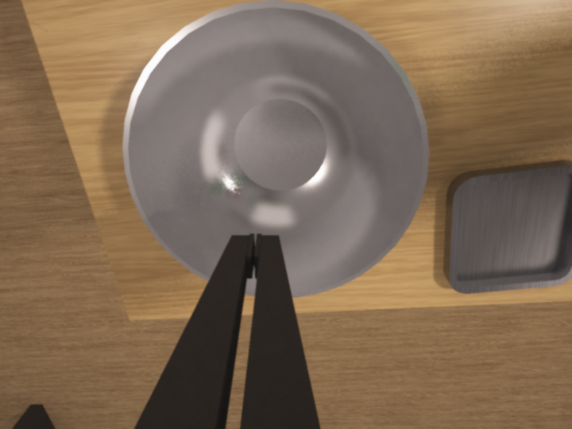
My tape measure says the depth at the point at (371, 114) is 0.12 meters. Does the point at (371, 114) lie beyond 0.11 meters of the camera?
Yes
